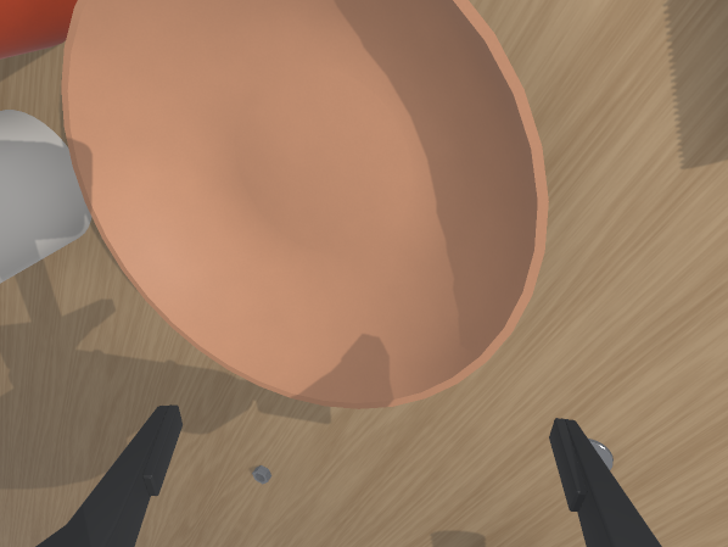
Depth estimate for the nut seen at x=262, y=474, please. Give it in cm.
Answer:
35 cm.
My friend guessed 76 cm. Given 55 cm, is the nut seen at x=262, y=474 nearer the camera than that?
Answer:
Yep.
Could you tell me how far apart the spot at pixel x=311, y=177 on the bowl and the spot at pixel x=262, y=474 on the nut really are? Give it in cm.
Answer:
20 cm.
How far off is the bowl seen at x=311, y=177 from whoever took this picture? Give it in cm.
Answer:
24 cm.
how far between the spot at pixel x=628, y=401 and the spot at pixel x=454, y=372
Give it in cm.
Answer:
8 cm.
